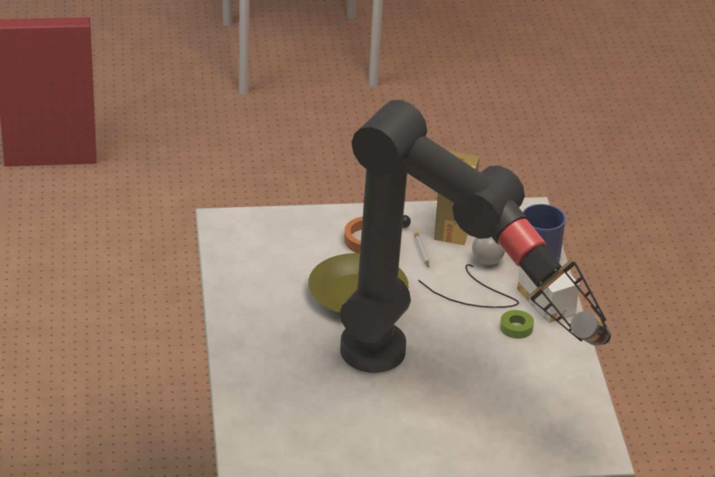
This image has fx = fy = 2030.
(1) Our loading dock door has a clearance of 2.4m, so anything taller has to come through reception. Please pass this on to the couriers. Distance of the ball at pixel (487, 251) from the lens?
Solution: 4.01m
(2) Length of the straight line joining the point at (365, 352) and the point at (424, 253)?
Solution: 0.36m
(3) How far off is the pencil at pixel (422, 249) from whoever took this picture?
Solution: 4.07m
